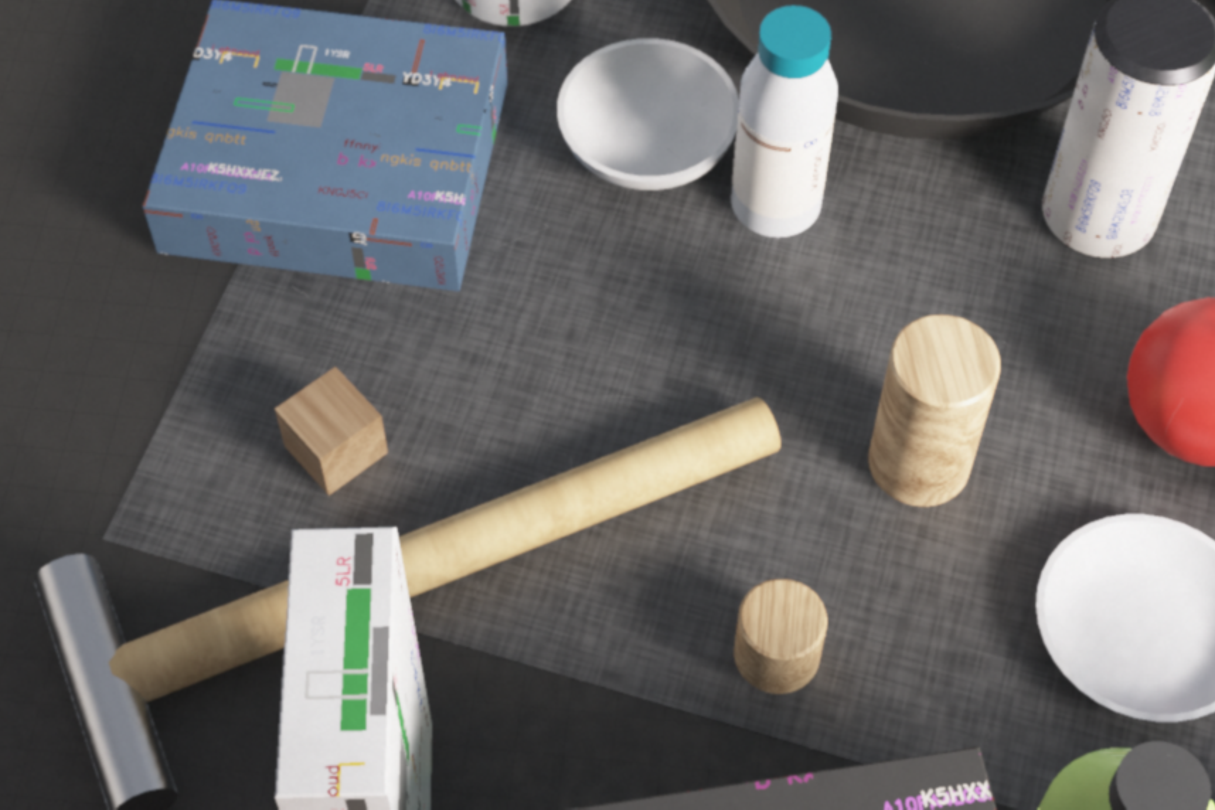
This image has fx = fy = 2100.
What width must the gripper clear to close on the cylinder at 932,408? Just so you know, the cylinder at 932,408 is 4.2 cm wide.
4.2 cm
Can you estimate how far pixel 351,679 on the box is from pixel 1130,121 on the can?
around 42.1 cm
